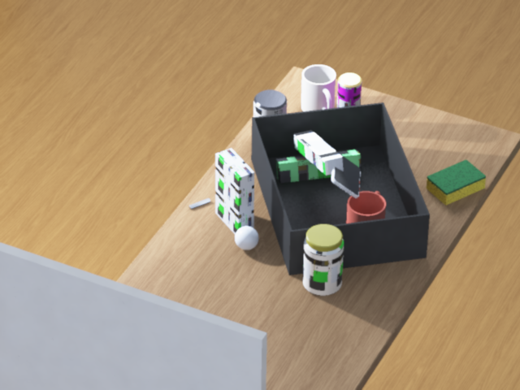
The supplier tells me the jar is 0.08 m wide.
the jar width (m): 0.08
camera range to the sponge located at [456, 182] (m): 4.98
